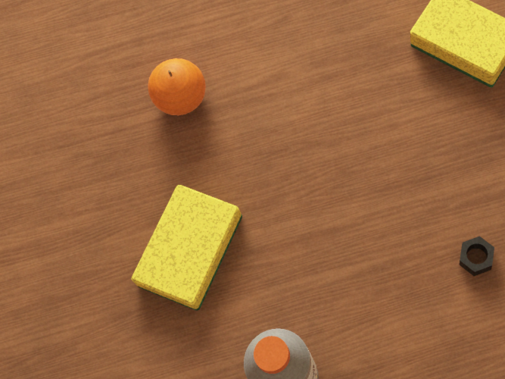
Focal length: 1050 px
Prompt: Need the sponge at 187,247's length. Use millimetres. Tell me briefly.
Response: The span of the sponge at 187,247 along its longest direction is 110mm.

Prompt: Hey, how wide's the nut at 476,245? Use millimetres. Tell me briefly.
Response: The physical width of the nut at 476,245 comes out to 31mm.

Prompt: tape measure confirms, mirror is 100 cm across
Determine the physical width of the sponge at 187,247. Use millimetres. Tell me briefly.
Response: Measured across, the sponge at 187,247 comes to 74mm.

